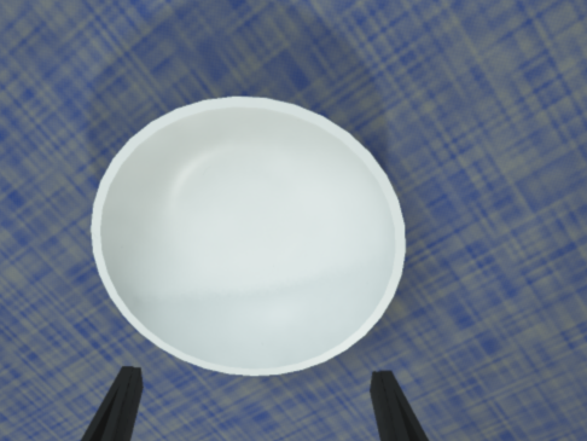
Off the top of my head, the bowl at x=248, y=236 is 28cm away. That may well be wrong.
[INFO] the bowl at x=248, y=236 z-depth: 20.6cm.
